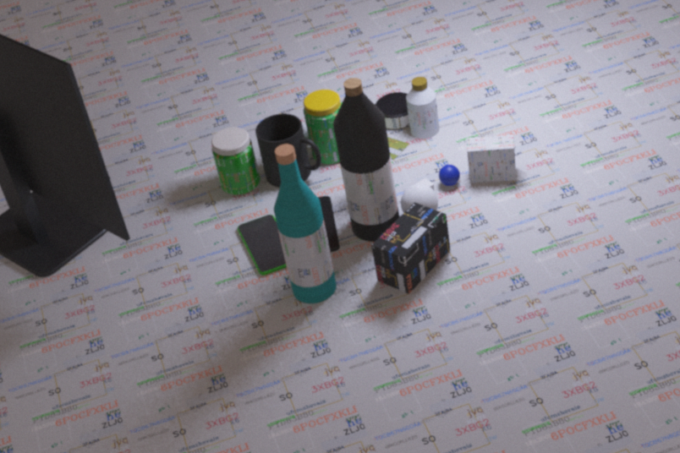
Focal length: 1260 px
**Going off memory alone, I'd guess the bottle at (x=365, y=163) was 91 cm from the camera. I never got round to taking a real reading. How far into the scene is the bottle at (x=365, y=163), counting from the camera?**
210 cm

